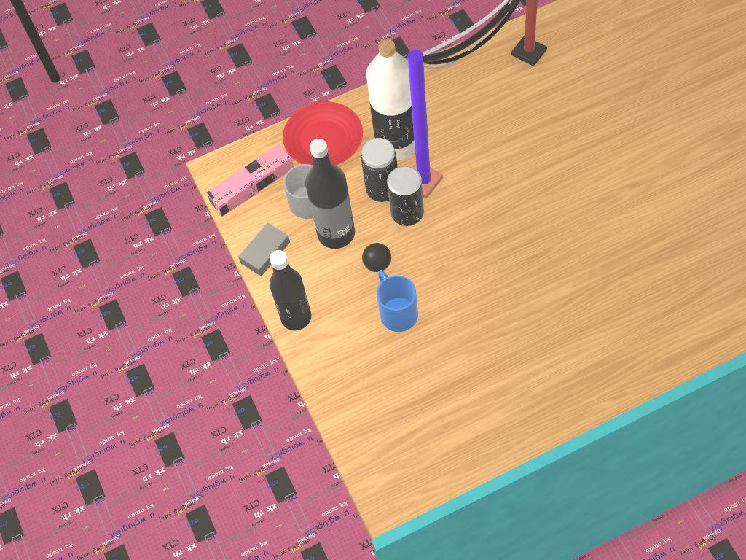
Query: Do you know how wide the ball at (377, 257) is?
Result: About 0.05 m
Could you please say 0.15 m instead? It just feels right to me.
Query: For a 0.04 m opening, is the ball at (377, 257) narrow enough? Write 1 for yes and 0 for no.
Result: 0
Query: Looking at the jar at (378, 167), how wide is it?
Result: About 0.06 m
